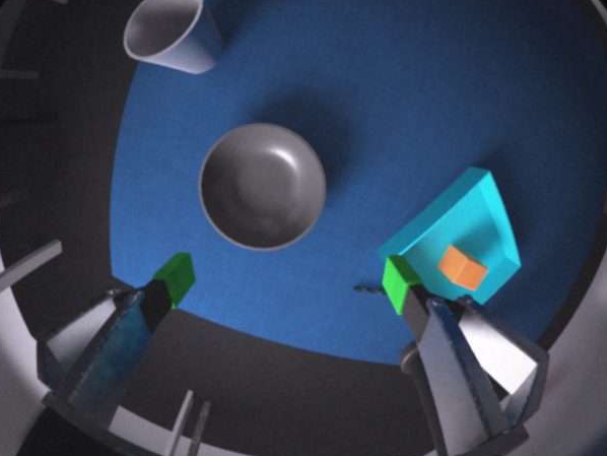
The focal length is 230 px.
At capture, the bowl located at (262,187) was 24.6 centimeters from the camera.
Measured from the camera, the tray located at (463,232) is 26 centimeters away.
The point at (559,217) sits 25.1 centimeters from the camera.
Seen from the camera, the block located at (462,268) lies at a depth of 23 centimeters.
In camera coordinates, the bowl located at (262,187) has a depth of 24.6 centimeters.
